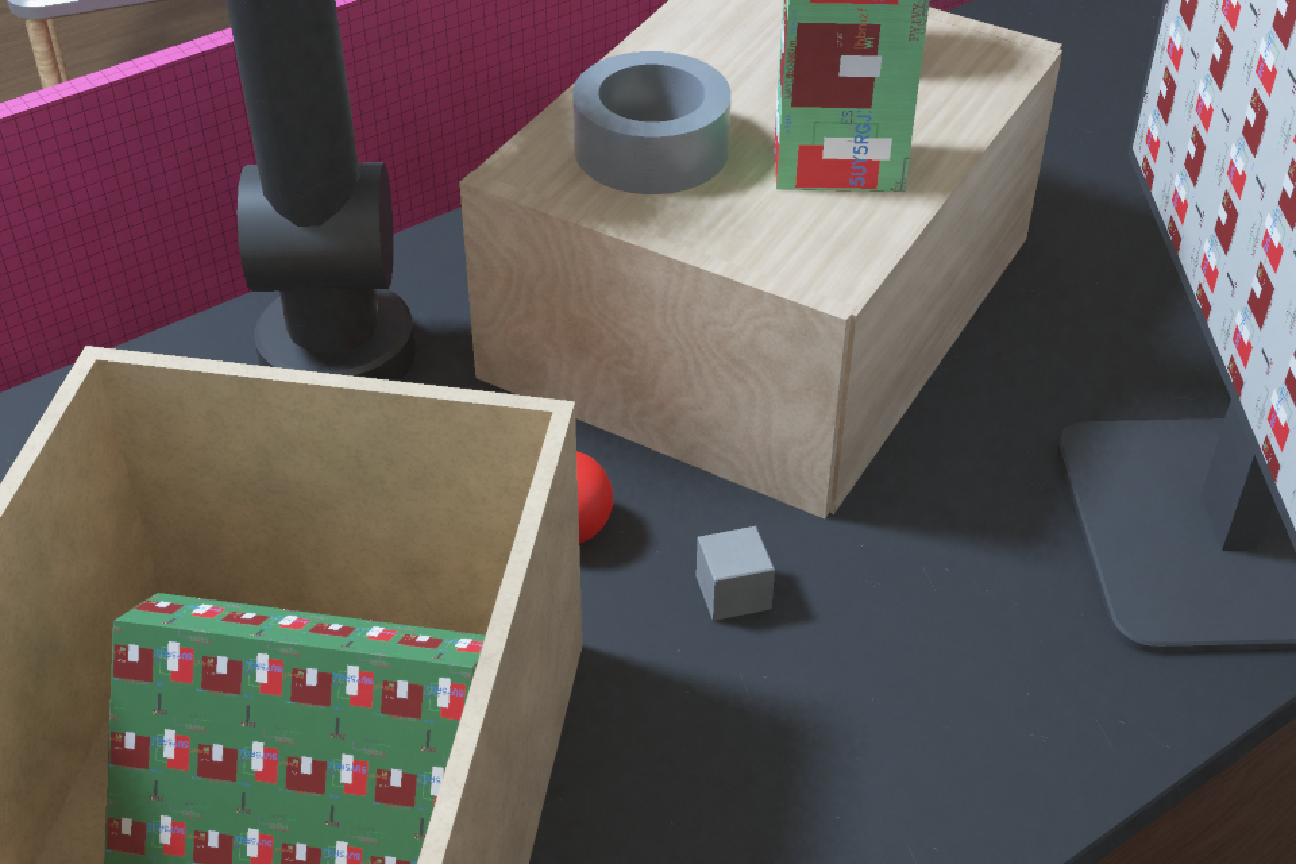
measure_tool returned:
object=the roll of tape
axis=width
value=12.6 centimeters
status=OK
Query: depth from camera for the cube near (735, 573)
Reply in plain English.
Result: The camera is 133.7 centimeters from the cube near (735, 573).
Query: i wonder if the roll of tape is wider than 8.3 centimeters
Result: yes
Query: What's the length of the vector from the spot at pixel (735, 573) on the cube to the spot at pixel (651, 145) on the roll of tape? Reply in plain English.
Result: I get 34.7 centimeters.
